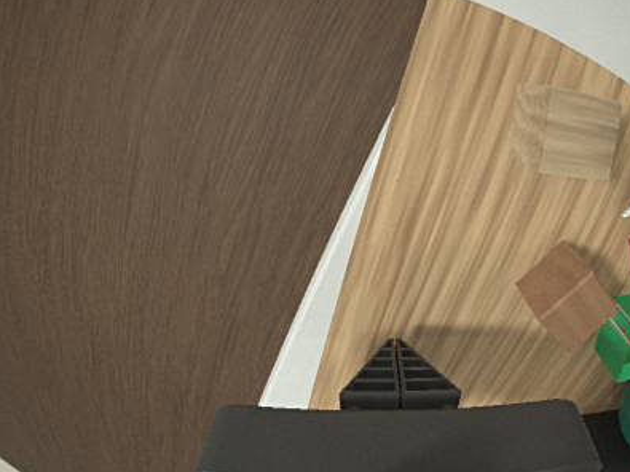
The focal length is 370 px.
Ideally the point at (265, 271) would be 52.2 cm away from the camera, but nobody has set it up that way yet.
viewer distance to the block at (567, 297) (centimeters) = 12.4
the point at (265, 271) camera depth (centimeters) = 104.9
